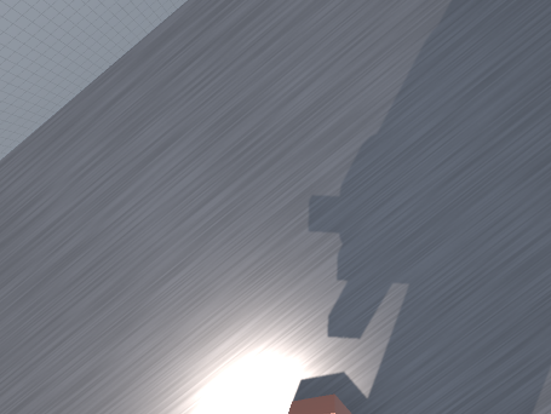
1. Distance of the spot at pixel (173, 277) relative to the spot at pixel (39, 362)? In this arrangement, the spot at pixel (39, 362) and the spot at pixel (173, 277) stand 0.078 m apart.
0.078 m
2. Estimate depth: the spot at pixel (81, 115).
0.195 m
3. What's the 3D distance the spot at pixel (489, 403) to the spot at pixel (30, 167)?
0.238 m
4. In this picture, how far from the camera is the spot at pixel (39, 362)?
0.193 m
